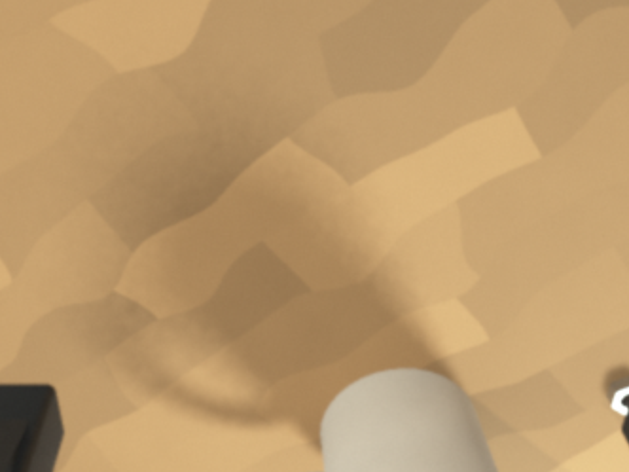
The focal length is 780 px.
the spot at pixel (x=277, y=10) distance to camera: 24.9 centimeters
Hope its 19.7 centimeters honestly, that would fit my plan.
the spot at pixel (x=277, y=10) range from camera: 24.9 centimeters
